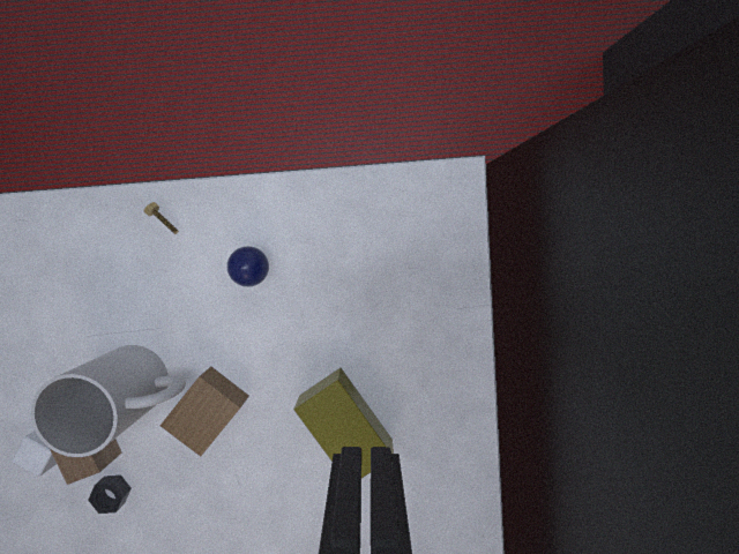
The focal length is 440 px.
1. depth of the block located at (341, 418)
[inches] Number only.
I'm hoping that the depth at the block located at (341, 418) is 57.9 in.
16.6
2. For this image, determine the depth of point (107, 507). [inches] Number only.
18.1
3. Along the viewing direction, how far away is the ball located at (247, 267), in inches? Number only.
16.1
